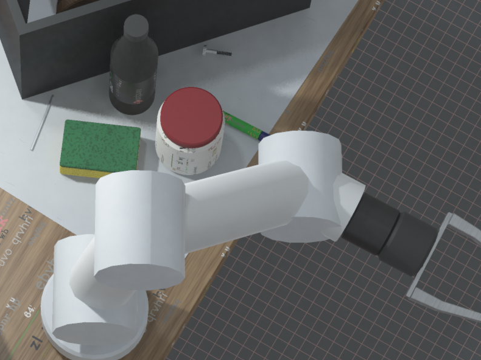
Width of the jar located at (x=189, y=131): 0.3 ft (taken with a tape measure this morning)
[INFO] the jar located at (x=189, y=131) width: 0.3 ft
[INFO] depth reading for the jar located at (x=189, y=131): 12.3 ft
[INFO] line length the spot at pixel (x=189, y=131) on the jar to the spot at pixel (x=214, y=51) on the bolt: 0.7 ft
